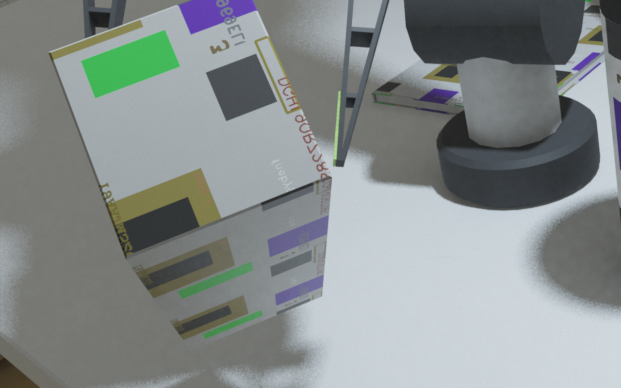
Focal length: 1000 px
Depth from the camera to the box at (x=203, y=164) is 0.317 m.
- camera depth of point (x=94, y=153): 0.318 m
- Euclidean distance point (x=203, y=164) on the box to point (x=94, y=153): 0.035 m
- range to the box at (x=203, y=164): 0.317 m
